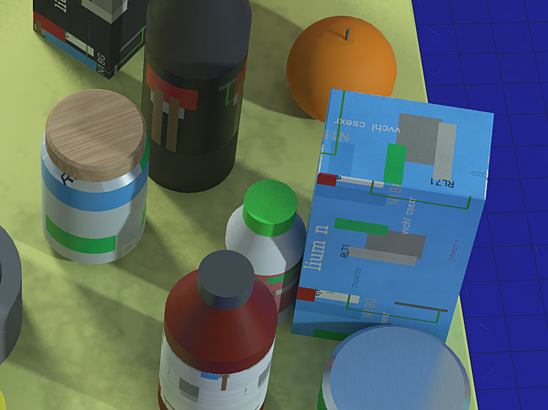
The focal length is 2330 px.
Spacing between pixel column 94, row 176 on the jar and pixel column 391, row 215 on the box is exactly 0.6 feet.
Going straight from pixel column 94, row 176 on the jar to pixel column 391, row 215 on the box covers 0.6 feet.
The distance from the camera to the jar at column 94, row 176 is 4.5 feet.
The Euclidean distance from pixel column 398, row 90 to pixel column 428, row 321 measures 0.7 feet.
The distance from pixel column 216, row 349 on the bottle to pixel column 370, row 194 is 0.4 feet.
